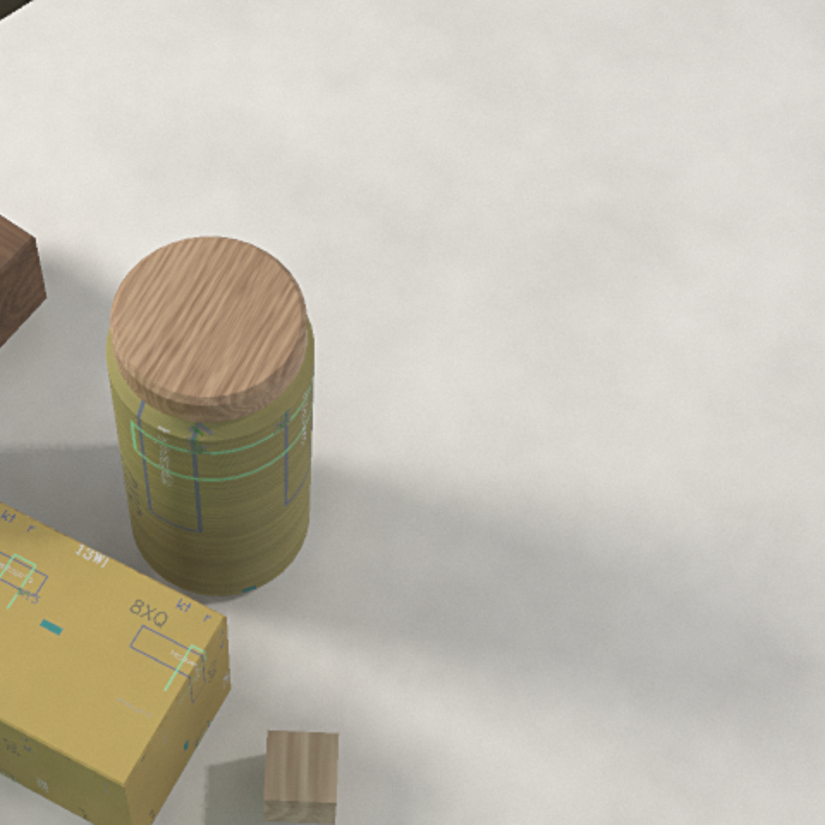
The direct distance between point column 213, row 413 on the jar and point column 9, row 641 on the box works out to 11 centimeters.
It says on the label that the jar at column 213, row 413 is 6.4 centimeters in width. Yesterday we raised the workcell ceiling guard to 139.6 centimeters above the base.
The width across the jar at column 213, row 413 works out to 6.4 centimeters.
